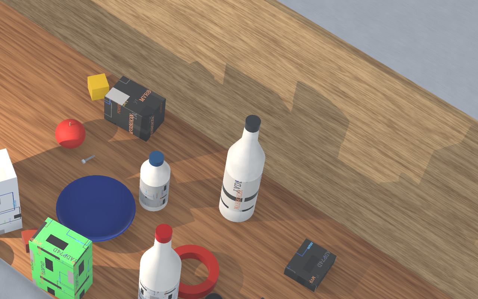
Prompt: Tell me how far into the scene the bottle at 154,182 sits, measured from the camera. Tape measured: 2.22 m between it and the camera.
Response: 2.22 m

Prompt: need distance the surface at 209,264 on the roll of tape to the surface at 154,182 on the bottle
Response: 0.21 m

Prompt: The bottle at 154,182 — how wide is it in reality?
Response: 0.06 m

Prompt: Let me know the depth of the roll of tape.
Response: 2.22 m

